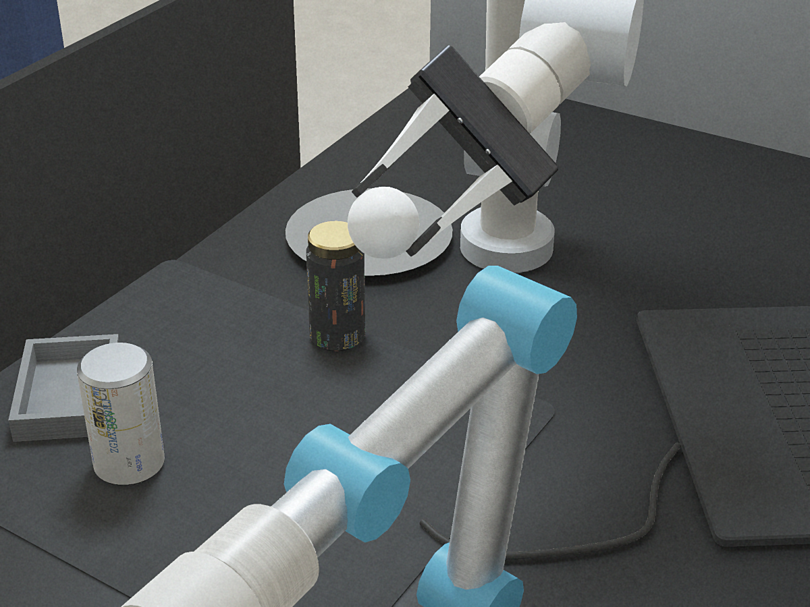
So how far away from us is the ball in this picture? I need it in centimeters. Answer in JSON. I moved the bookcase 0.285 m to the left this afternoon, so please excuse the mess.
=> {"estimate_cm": 97.9}
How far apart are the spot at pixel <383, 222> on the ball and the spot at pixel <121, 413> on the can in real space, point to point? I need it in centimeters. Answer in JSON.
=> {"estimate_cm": 32.1}
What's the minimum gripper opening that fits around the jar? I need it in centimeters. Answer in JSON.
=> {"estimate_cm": 5.8}
